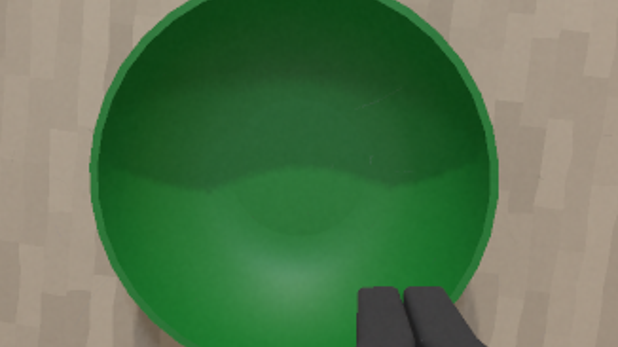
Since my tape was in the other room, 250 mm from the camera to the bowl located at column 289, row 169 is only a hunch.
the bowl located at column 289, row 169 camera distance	277 mm
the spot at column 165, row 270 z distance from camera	259 mm
